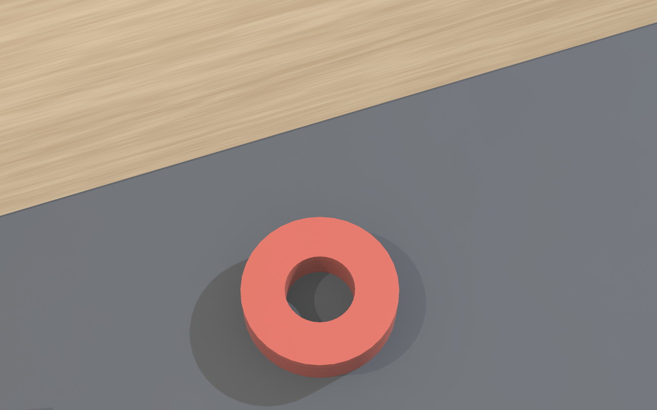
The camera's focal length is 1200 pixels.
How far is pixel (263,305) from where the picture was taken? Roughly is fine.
54 cm.
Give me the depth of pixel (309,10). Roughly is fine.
104 cm.
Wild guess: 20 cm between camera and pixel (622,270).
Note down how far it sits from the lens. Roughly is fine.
57 cm.
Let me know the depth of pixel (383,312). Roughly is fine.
54 cm.
